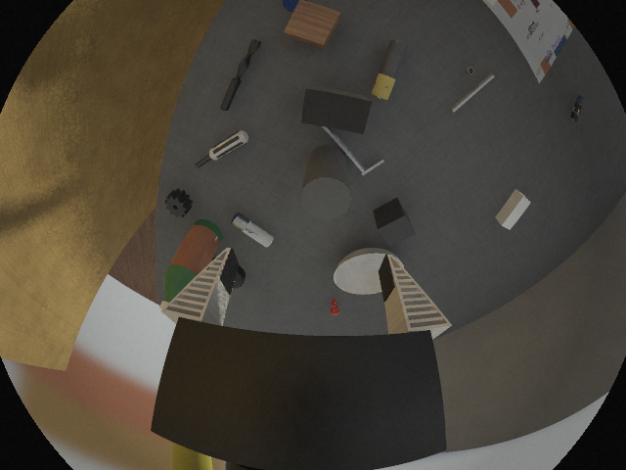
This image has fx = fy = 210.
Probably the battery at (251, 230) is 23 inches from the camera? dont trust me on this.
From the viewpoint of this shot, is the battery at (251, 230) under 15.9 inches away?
Yes
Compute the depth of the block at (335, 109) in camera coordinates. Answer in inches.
The camera is 6.1 inches from the block at (335, 109).
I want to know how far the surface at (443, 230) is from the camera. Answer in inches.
Depth: 12 inches.
